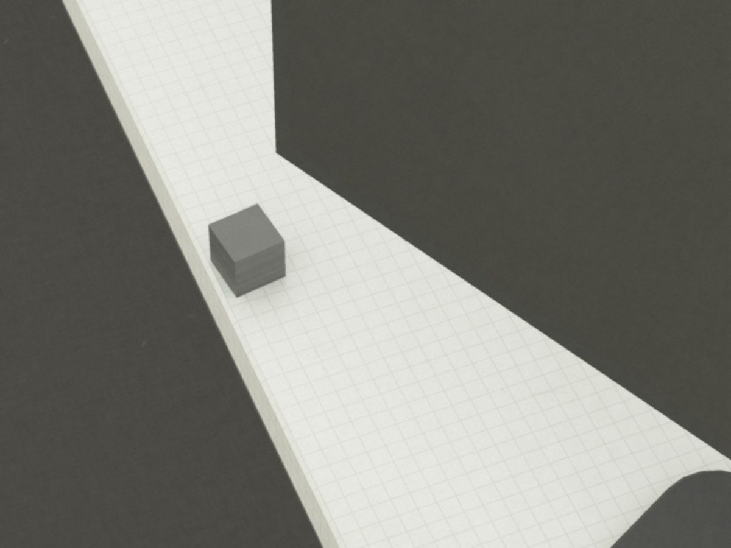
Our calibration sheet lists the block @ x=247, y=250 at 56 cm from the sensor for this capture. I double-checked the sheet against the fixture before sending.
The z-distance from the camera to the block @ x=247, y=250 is 56 cm.
